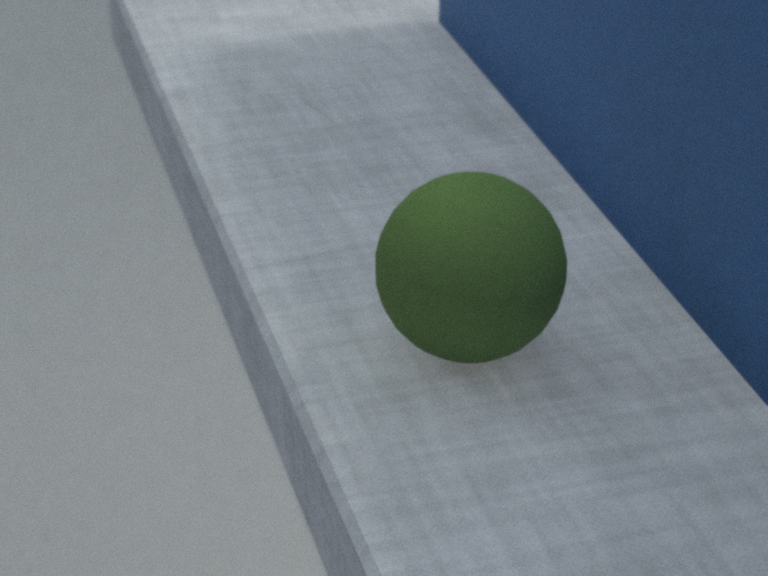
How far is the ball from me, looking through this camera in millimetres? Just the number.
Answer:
316
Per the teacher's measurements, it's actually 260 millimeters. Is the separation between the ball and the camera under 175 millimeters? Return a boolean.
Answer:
false
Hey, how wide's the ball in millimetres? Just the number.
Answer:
34
